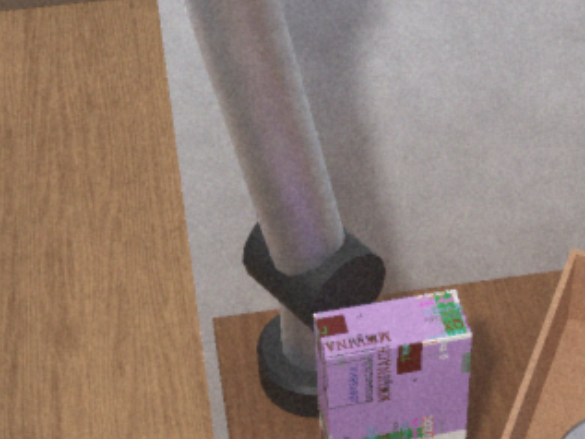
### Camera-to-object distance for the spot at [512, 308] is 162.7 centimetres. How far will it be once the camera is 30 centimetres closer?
132.7 centimetres.

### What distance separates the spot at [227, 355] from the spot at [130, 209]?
About 167.9 centimetres.

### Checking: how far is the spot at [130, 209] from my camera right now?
About 324.9 centimetres.

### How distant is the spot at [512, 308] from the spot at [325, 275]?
About 31.1 centimetres.

